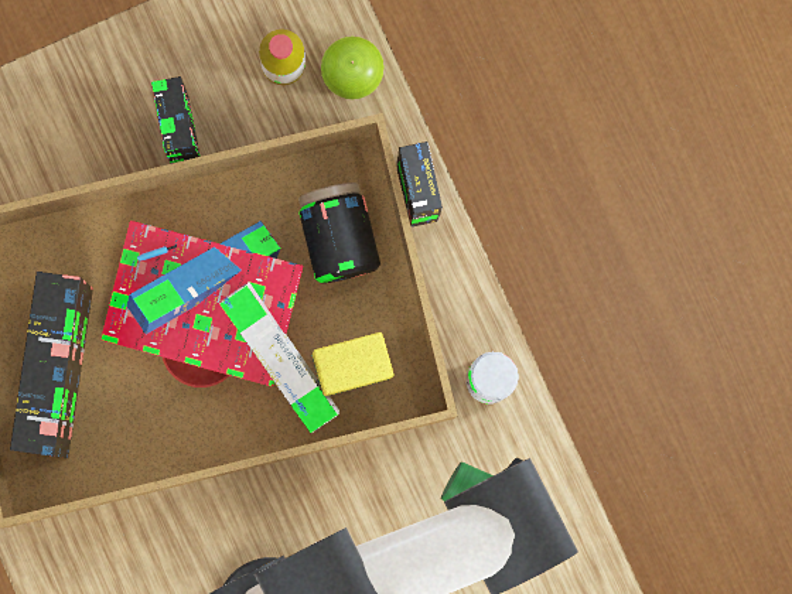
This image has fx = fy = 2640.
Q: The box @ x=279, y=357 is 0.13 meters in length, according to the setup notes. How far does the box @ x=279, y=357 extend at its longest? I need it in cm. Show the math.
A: Physical span = 13.0 cm (as stated)
No estimate is needed, so the answer is 13.0 cm.
